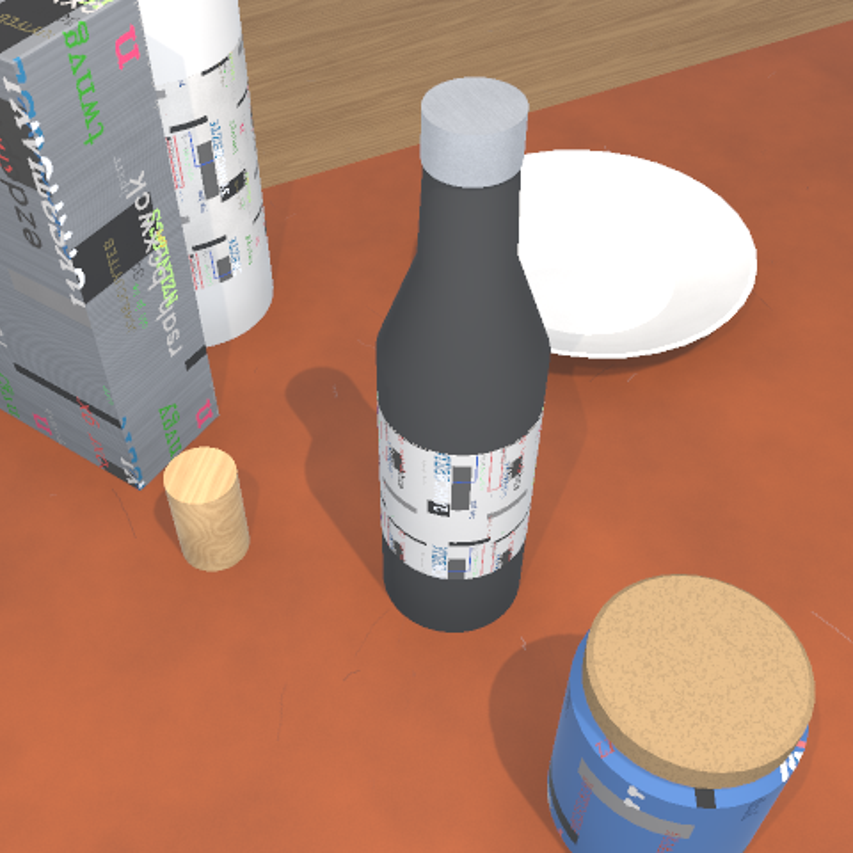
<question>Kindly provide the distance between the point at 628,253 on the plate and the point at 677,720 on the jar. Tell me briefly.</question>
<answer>My estimate is 35.3 centimetres.</answer>
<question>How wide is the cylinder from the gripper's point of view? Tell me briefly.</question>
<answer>That'd be about 2.9 centimetres.</answer>
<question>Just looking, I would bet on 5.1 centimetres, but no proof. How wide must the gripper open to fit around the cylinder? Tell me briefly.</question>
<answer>My estimate is 2.9 centimetres.</answer>
